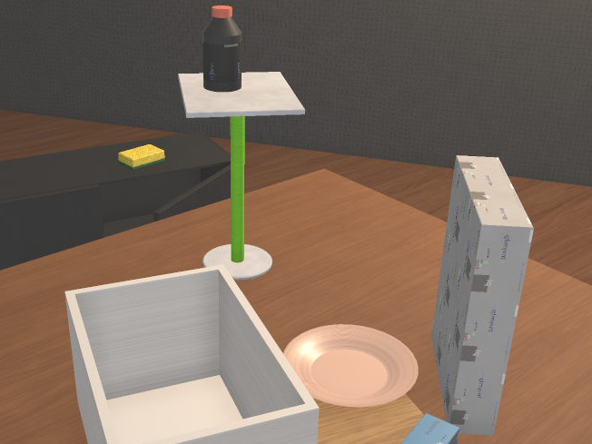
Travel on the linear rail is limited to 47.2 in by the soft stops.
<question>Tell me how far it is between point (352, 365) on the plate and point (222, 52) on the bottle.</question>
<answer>Approx. 19.9 in</answer>
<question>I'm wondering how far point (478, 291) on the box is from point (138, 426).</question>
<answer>Approx. 17.7 in</answer>
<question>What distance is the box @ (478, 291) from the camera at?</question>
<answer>Approx. 34.2 in</answer>
